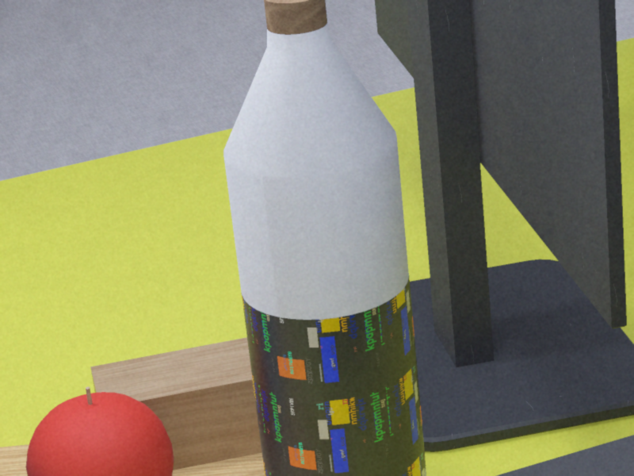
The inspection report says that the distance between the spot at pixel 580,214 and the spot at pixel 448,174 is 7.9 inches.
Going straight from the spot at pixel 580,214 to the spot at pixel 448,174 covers 7.9 inches.
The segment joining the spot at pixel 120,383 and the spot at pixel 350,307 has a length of 9.4 inches.
